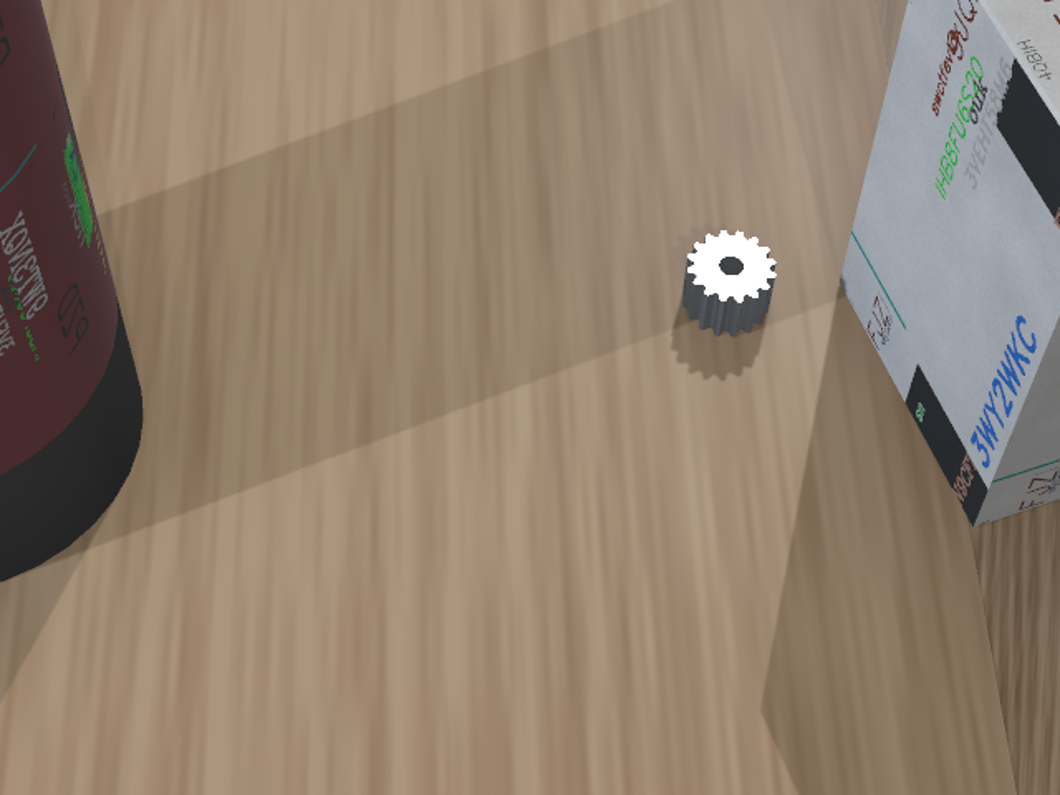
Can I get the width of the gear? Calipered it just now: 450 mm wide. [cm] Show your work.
450 mm can't be right, so I'll go by the picture.
Distance from the camera ≈ 49.0 cm
Edges: (684, 278), (773, 289)
Span in the image = √((773 - 684)² + (289 - 278)²) = 90 px
Focal length ≈ 2010 px
Physical span = distance from the camera · span in the image / focal length = 49.0 · 90 / 2010 = 2.2 cm
